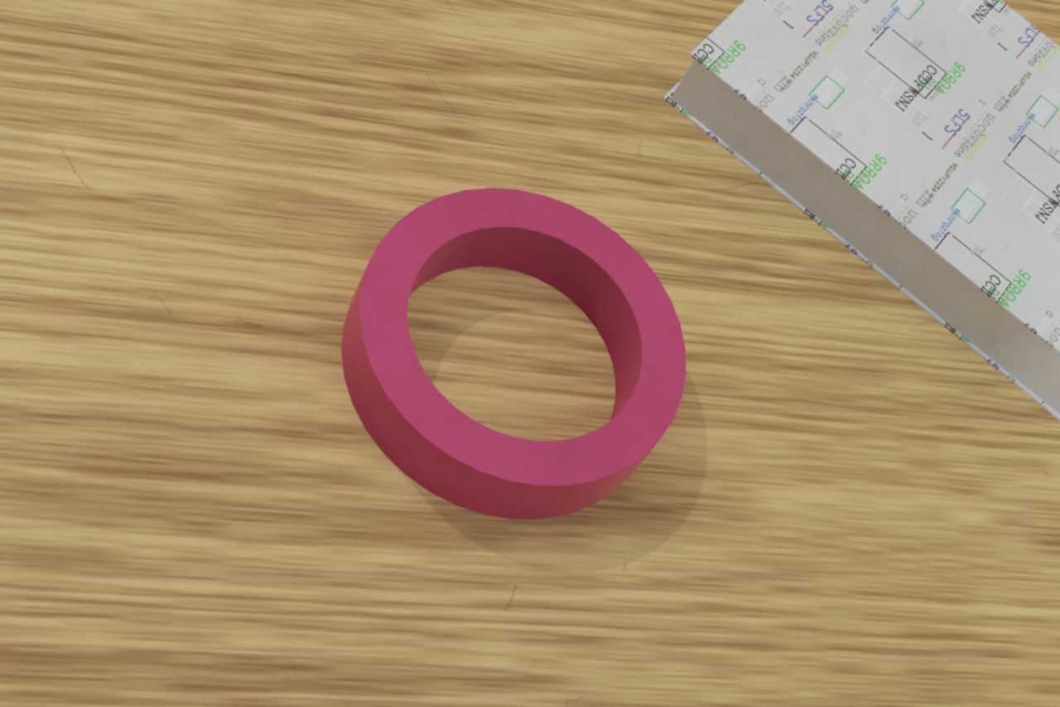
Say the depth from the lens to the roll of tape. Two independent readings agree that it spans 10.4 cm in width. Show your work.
Physical span ≈ 10.4 cm (given)
Edges: (361, 279), (665, 431)
Apparent span = √((665 - 361)² + (431 - 279)²) = 340 px
Focal length ≈ 1860 px
Depth = focal length · physical span / apparent span = 1860 · 10.4 / 340 = 56.9 cm
